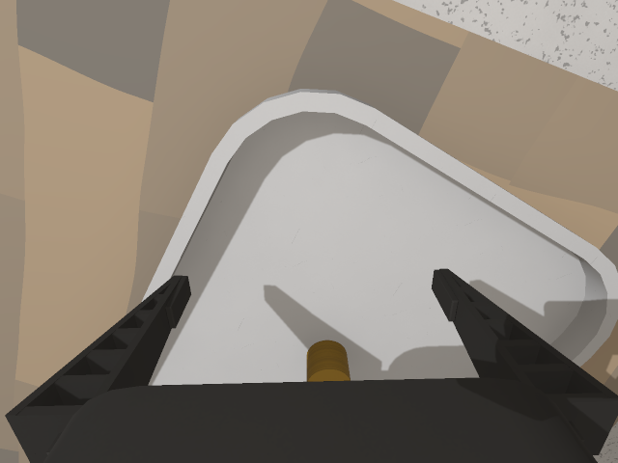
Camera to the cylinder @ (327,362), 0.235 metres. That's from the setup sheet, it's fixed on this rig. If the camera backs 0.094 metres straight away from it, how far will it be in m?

That would be 0.329 metres.

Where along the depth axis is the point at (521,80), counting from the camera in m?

The camera is 0.191 metres from the point at (521,80).

